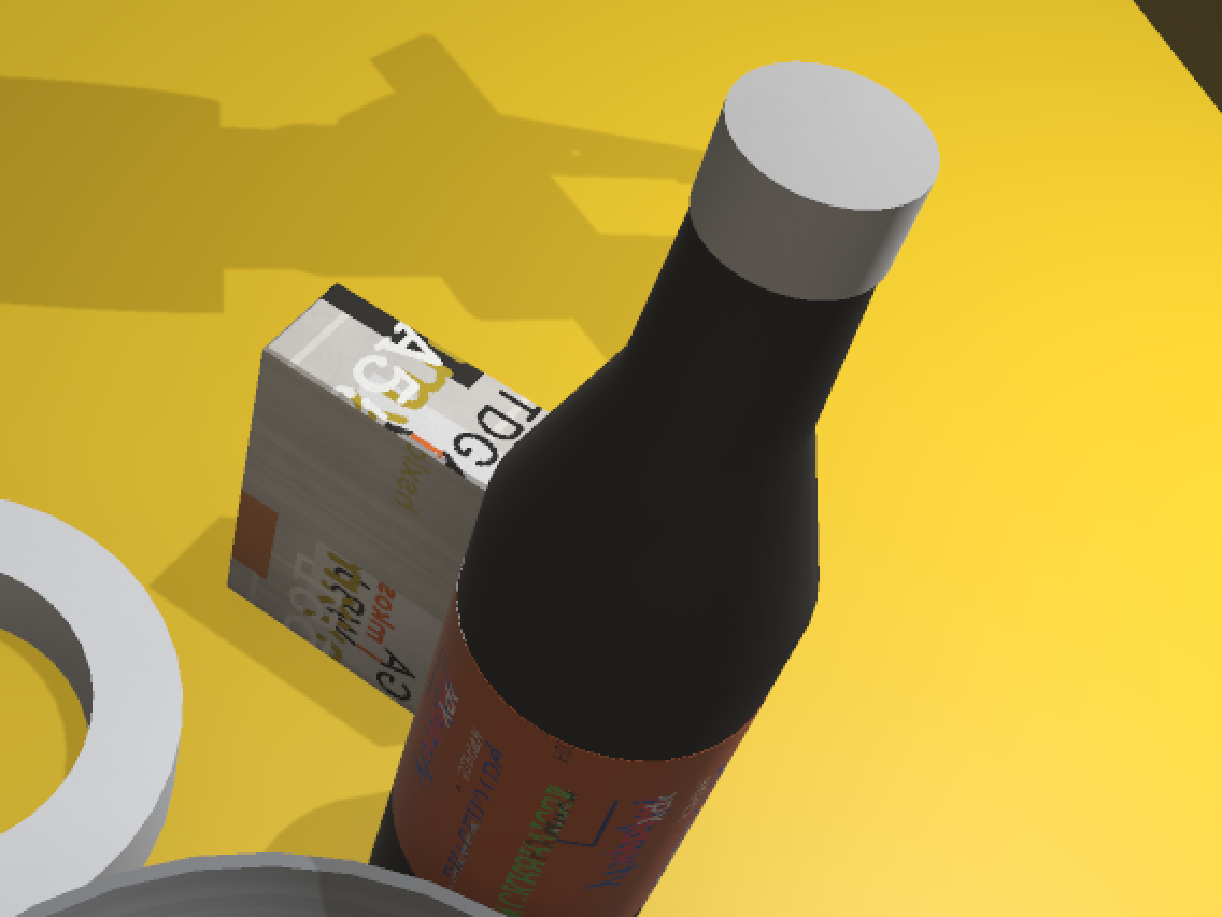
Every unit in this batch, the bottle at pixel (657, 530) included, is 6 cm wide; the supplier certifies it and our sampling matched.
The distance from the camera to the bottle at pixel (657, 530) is 32 cm.
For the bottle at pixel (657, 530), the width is 6 cm.
